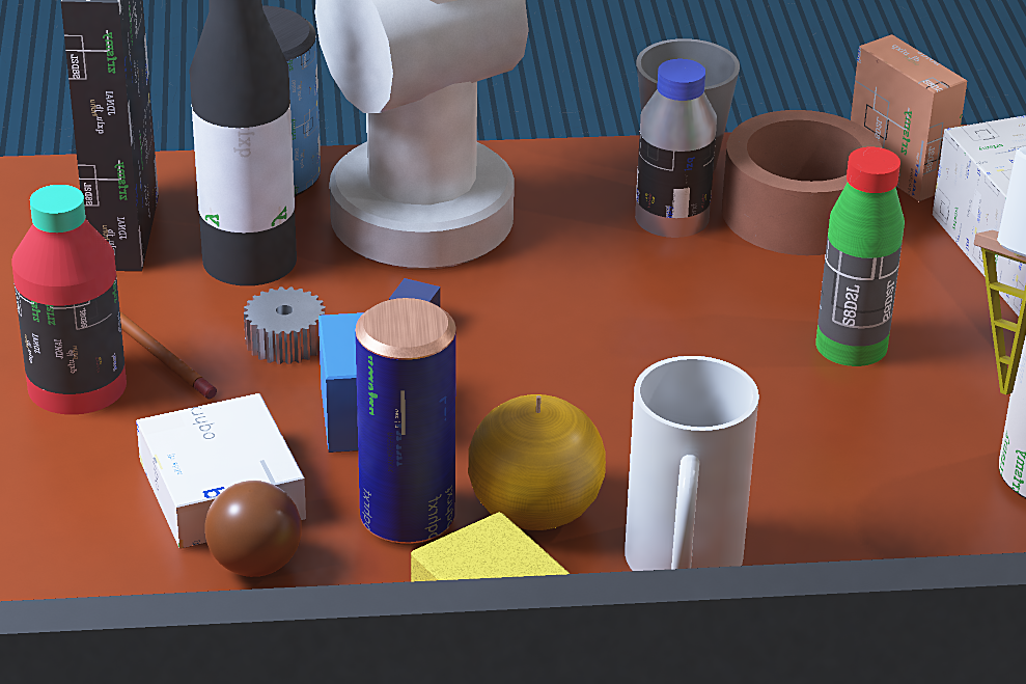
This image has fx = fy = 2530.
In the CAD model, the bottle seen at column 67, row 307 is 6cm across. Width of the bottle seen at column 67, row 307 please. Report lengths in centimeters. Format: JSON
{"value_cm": 6}
